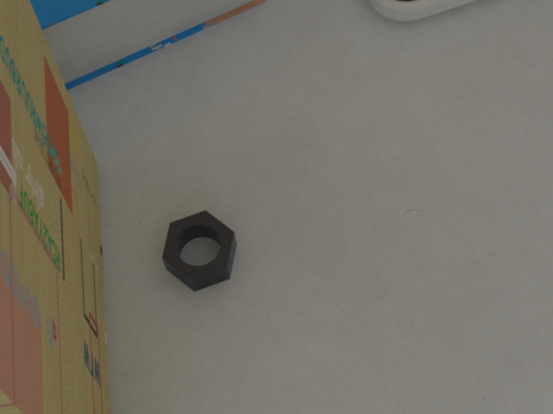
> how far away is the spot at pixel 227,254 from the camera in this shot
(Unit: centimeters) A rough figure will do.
30 cm
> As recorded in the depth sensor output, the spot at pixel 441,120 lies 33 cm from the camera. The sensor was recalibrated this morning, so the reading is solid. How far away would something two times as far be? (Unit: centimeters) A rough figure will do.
66 cm
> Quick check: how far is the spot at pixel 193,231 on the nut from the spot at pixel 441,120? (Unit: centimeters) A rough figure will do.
7 cm
